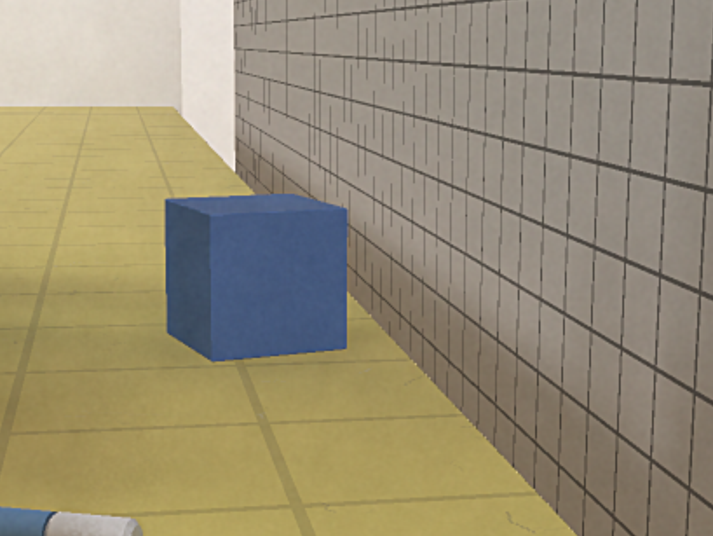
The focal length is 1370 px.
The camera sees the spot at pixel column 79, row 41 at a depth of 173 cm.
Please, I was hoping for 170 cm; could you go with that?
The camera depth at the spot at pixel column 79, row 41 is 173 cm.
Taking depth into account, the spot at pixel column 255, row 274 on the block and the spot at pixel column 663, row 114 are 13 cm apart.
